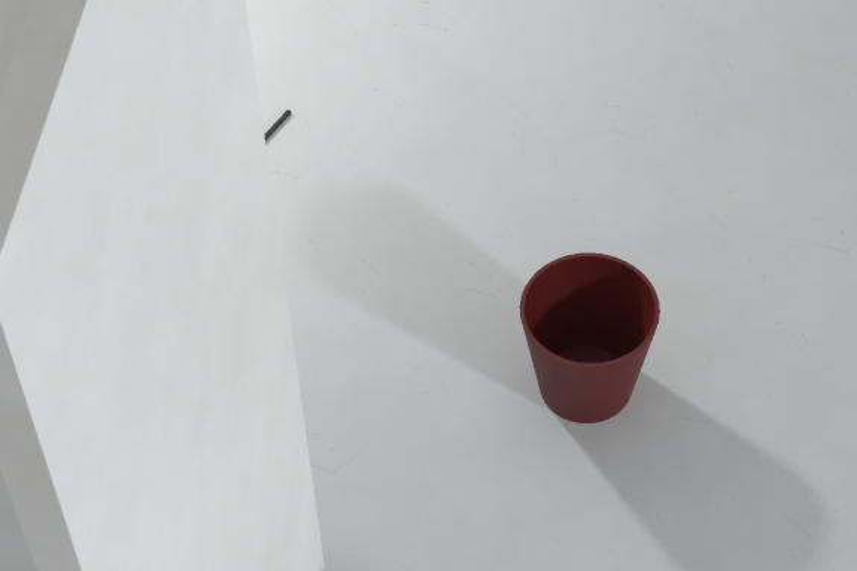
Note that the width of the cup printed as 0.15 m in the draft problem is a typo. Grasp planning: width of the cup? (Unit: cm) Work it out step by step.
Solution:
Depth ~ 146.4 cm
Edge pixels: (520, 311), (644, 358)
Apparent span = sqrt((644 - 520)**2 + (358 - 311)**2) = 133 px
Focal length ~ 2250 px
Real span = depth * apparent span / focal length = 146.4 * 133 / 2250 = 8.7 cm
